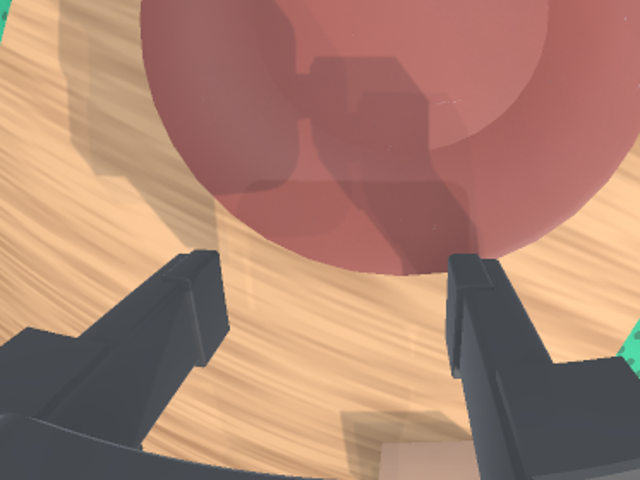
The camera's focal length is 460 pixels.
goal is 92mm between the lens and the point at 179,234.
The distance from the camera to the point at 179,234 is 164mm.
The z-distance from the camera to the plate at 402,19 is 120mm.
